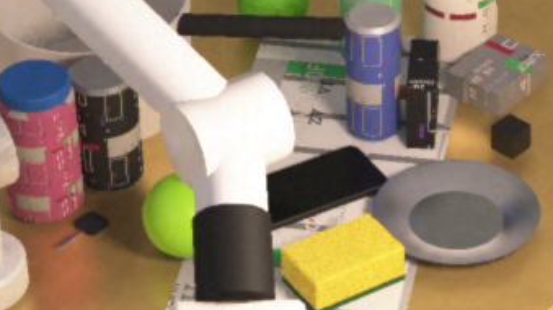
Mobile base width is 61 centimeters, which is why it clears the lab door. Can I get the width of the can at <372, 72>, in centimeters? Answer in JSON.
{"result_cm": 5}
